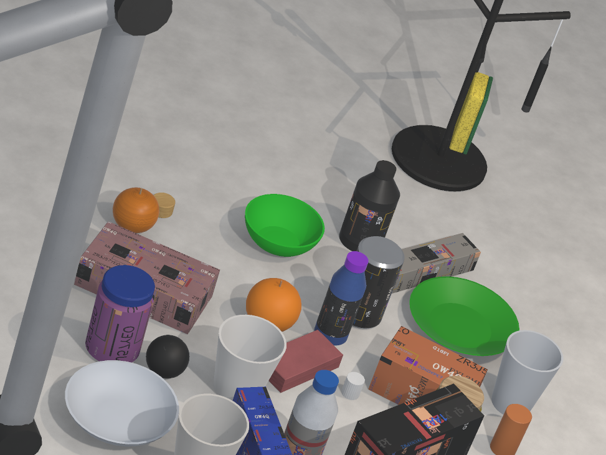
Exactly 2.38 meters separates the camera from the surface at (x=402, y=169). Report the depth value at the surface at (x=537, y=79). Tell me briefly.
The camera is 2.37 meters from the surface at (x=537, y=79).
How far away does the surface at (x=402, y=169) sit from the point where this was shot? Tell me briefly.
It's 2.38 meters away.
